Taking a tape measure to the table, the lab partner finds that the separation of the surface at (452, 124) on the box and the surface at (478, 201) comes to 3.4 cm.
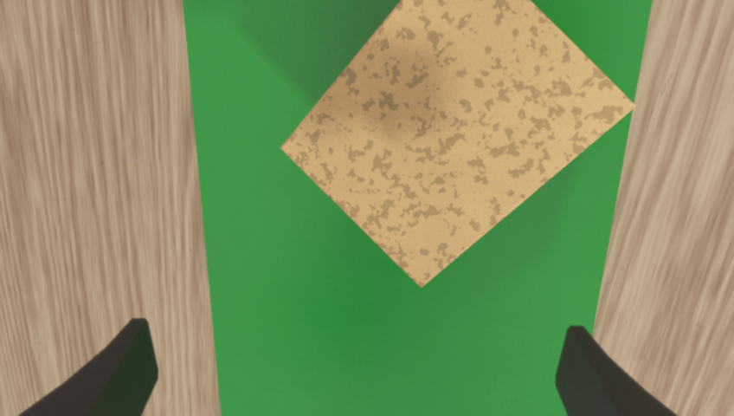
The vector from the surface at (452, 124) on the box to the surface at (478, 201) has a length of 3.4 cm.
